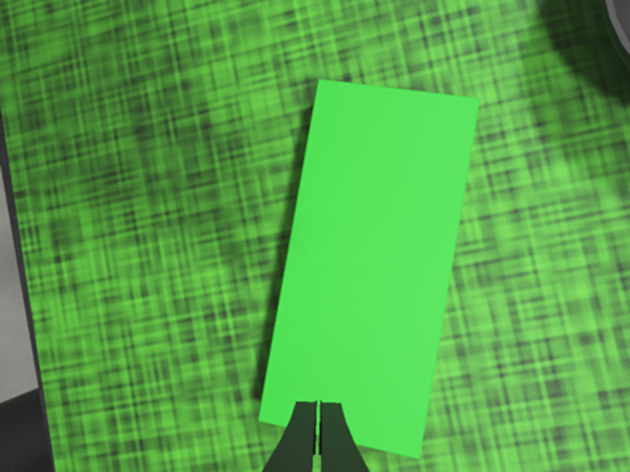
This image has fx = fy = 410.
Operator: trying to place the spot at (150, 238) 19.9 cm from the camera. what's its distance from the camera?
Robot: 26.6 cm
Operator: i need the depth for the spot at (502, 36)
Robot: 24.3 cm
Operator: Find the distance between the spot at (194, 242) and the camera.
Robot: 26.2 cm
